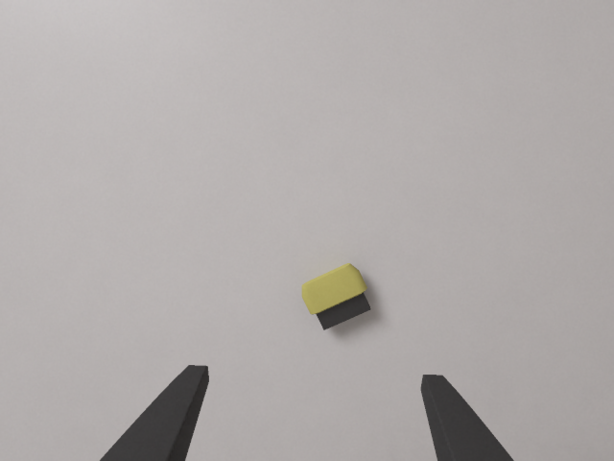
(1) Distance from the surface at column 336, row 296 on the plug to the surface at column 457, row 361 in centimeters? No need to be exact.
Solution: 8
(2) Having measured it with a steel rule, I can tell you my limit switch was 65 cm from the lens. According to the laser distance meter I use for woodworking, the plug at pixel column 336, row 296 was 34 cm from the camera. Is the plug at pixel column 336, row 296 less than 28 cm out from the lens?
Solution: no
